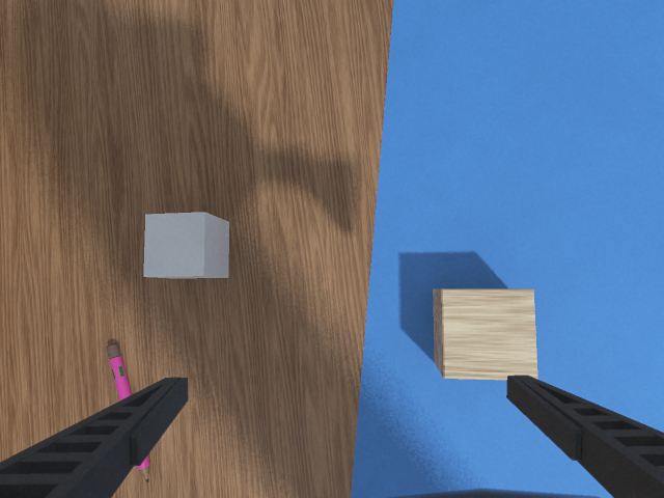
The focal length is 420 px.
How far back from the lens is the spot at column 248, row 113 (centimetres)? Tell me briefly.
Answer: The camera sees the spot at column 248, row 113 at a depth of 32.2 cm.
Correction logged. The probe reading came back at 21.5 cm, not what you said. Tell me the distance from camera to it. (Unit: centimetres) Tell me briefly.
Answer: The distance between the lens and the spot at column 248, row 113 is 21.5 cm.
